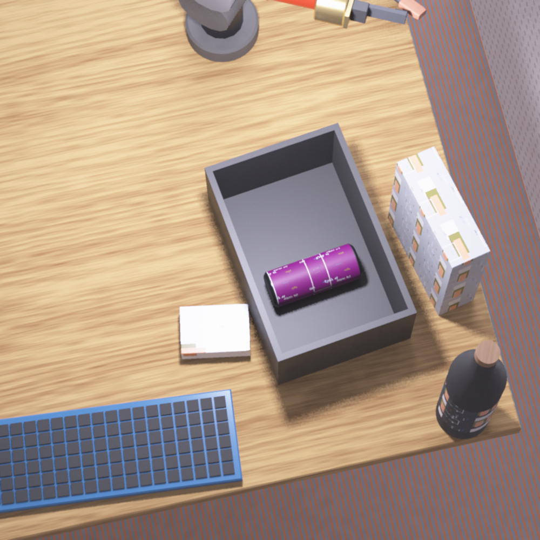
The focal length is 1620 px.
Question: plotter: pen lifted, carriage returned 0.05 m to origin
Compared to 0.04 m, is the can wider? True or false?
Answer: True.

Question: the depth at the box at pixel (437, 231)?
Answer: Its depth is about 2.14 m.

